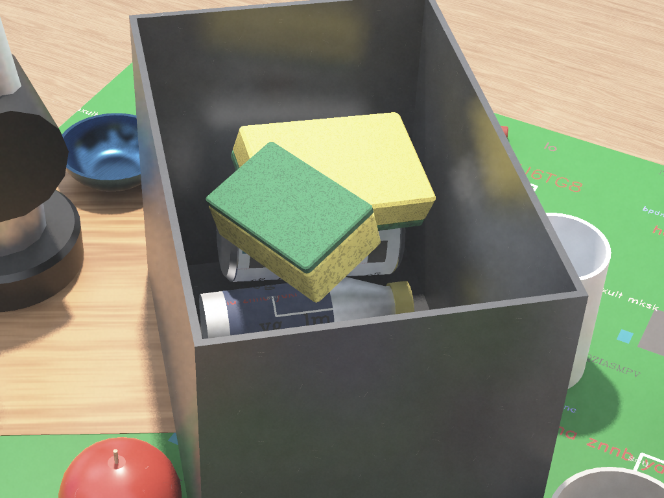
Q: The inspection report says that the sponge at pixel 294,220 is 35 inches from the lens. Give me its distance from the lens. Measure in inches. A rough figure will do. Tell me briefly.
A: The answer is 35 inches.
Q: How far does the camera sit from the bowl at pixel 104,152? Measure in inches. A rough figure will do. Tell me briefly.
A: Depth: 51 inches.
